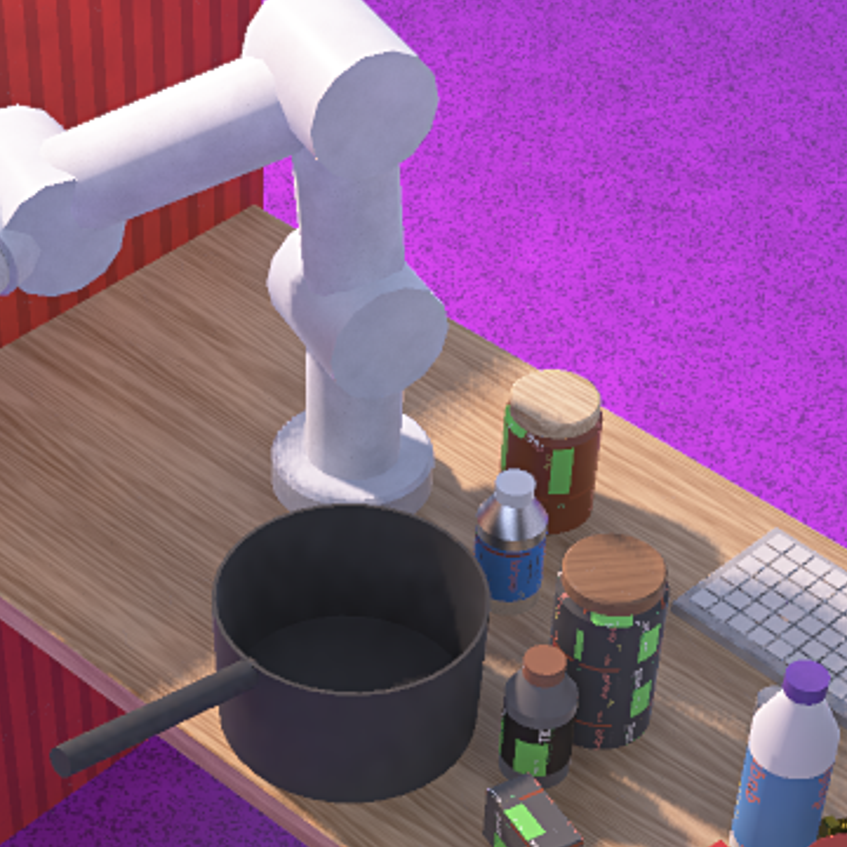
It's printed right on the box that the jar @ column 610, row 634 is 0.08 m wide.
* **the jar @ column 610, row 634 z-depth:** 1.79 m
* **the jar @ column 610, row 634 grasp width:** 0.08 m
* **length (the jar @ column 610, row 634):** 0.17 m
